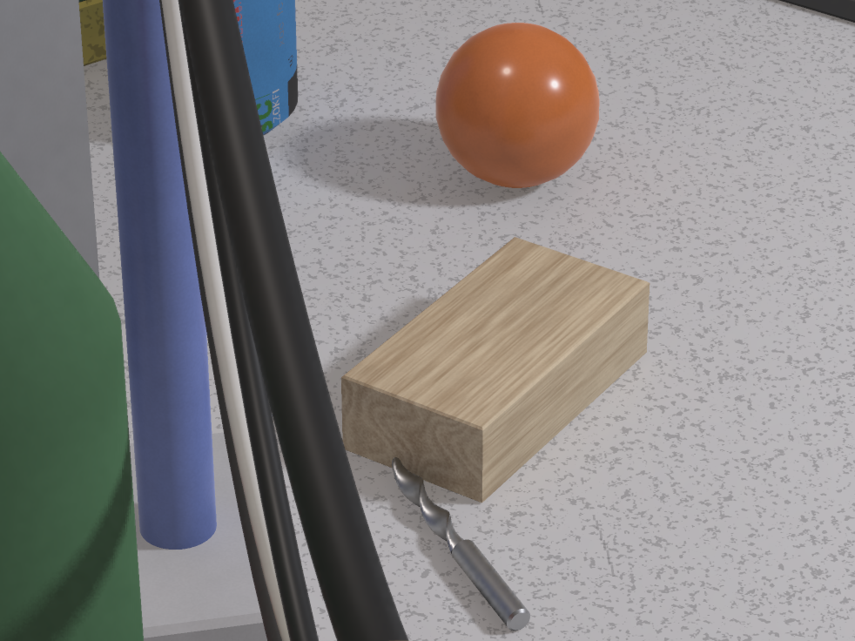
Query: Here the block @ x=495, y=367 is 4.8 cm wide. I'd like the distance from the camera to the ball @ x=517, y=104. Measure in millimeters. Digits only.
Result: 840
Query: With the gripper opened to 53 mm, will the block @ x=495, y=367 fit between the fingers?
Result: yes
